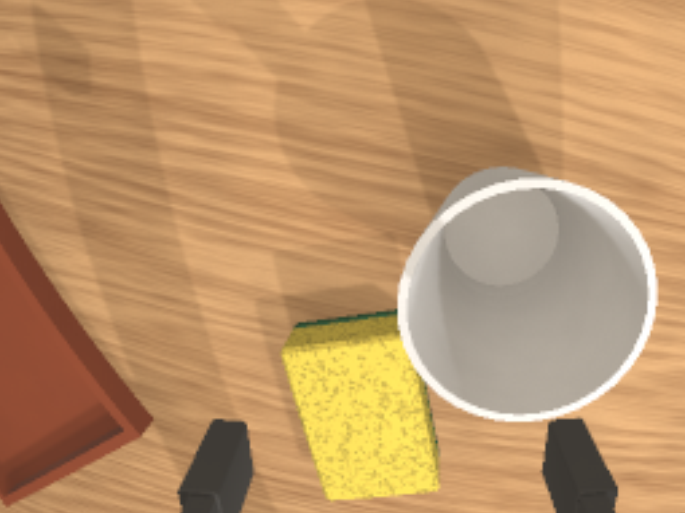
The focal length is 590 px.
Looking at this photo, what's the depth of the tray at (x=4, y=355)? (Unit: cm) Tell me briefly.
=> Depth: 33.5 cm.
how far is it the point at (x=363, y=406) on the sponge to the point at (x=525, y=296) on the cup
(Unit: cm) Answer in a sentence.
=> It's about 8.9 cm.
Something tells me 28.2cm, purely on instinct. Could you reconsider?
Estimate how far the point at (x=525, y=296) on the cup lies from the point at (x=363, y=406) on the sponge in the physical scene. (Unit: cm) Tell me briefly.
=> Close to 8.9 cm.
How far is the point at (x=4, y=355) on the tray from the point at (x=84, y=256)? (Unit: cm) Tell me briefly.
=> About 10.3 cm, straight-line.
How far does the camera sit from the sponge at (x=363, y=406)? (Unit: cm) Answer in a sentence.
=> It's about 26.9 cm away.
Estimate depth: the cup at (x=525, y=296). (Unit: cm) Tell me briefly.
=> Roughly 25.4 cm from the viewpoint.
